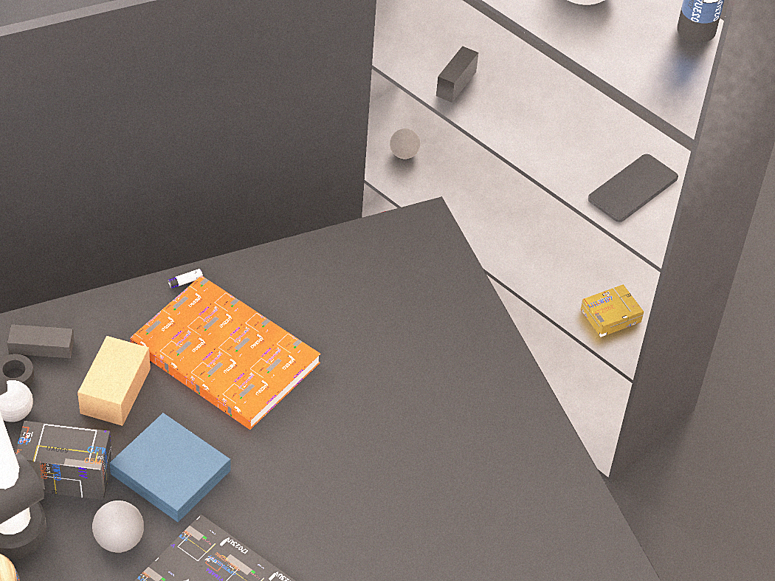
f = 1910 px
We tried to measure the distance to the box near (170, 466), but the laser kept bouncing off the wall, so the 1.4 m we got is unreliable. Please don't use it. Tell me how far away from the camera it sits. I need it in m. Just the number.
2.54
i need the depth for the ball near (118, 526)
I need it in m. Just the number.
2.44
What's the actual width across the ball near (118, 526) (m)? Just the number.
0.07
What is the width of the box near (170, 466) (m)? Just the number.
0.13
